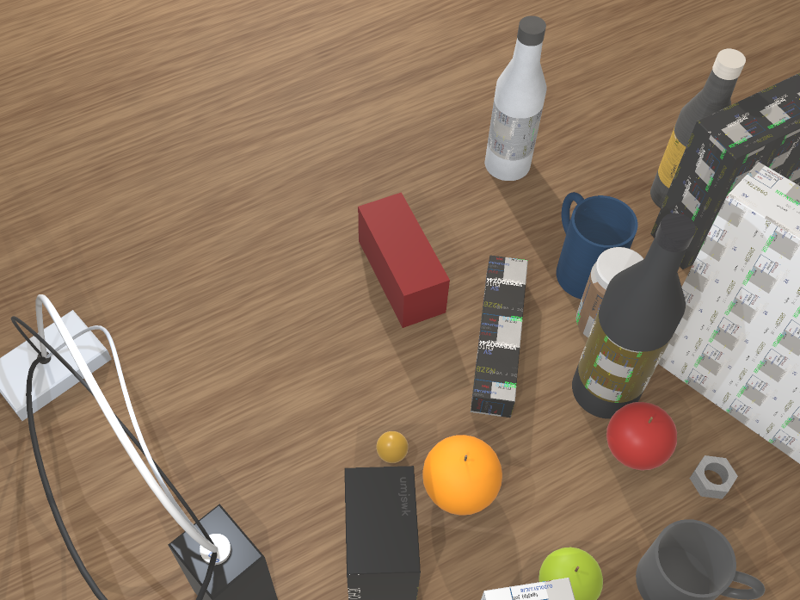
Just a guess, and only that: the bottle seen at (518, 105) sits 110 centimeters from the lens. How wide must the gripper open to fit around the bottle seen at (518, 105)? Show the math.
Distance from the camera ≈ 113.3 cm
Endpoints: (495, 93), (543, 103)
Span in pixels = √((543 − 495)² + (103 − 93)²) = 49 px
Focal length ≈ 950 px
Real span = distance from the camera × span in pixels / focal length = 113.3 × 49 / 950 = 5.8 cm
